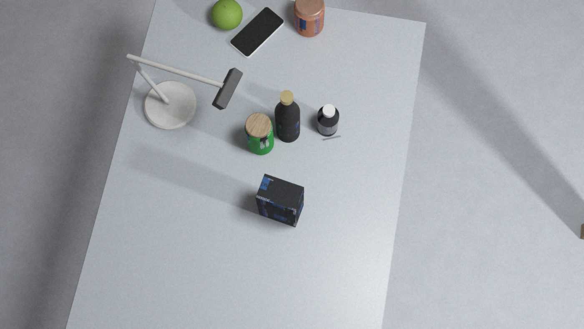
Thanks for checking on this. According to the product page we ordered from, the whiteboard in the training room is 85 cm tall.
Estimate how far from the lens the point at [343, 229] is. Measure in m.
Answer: 1.67 m
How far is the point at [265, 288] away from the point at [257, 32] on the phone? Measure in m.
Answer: 0.67 m
